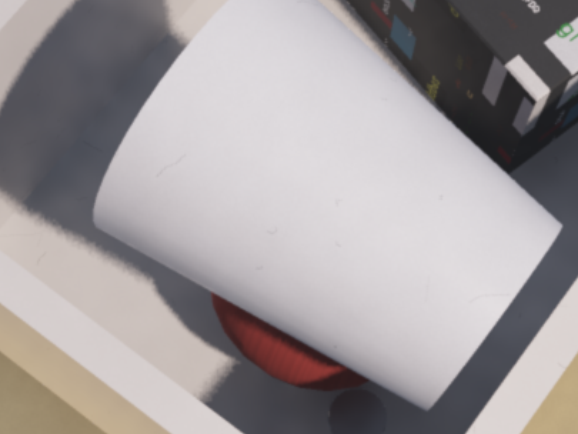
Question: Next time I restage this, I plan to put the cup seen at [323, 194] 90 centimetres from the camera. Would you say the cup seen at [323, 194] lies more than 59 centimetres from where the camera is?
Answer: nope

